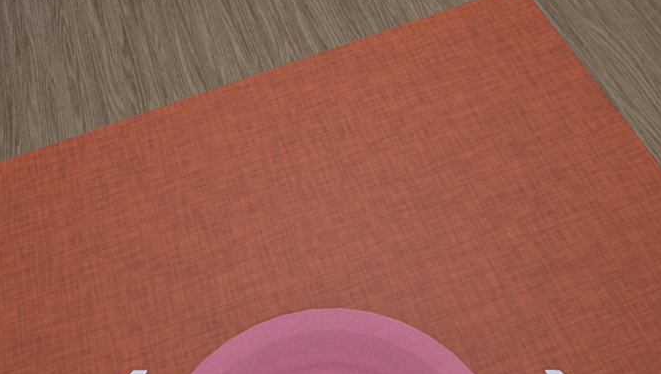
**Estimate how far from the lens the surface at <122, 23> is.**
62.3 inches.

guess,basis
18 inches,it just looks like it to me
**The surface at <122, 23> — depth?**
62.3 inches.

